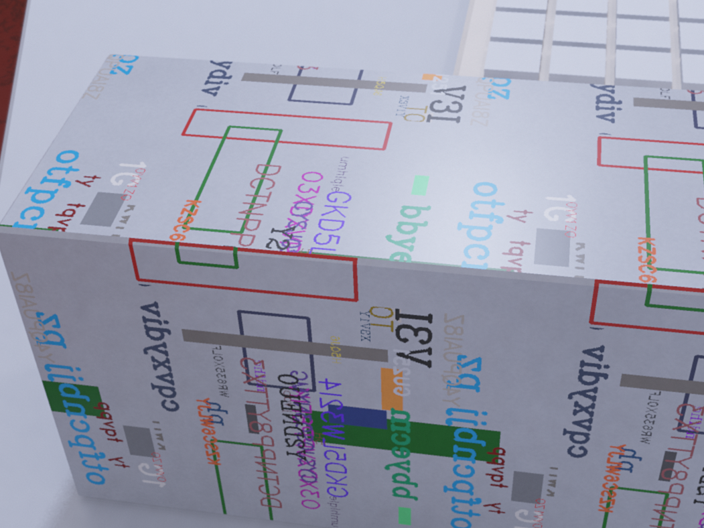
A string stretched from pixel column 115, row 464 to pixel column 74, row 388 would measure 1 in.
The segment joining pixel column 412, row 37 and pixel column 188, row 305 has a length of 8 in.
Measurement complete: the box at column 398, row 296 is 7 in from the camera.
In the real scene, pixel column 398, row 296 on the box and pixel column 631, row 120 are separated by 2 in, point to point.
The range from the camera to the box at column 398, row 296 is 7 in.
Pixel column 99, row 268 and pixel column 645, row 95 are 4 in apart.
